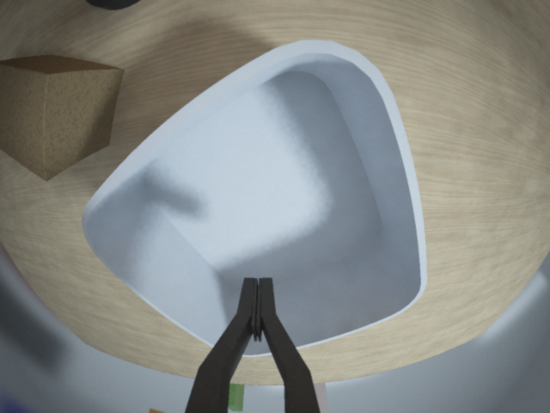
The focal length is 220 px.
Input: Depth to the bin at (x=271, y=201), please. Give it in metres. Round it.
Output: 0.18m
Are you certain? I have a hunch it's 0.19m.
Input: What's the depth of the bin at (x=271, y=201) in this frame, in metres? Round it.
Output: 0.18m
